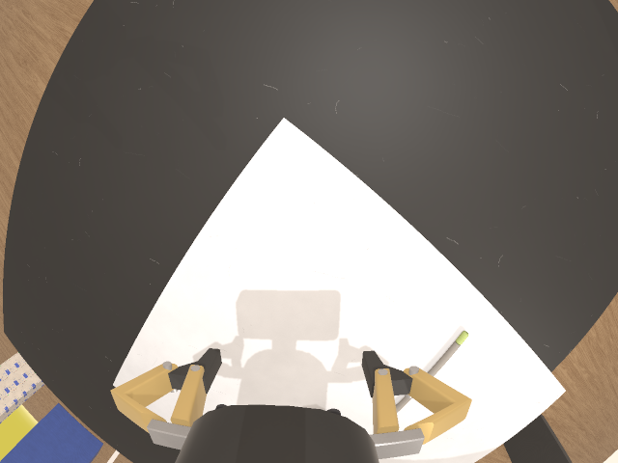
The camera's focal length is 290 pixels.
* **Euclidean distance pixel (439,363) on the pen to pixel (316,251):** 16.4cm
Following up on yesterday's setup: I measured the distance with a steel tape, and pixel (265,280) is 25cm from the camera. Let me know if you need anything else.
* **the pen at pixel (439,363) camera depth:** 24.6cm
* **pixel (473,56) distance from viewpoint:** 18.7cm
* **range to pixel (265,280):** 25cm
